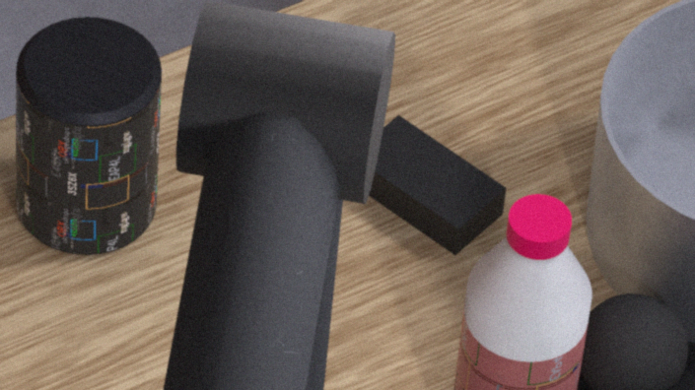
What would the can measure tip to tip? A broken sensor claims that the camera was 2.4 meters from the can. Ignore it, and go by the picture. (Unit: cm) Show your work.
Distance ≈ 223.9 cm
Edge pixels: (88, 17), (88, 254)
Apparent span = 254 − 17 = 237 px
Focal length ≈ 4350 px
Actual span = distance × apparent span ÷ focal length = 223.9 × 237 ÷ 4350 = 12.2 cm
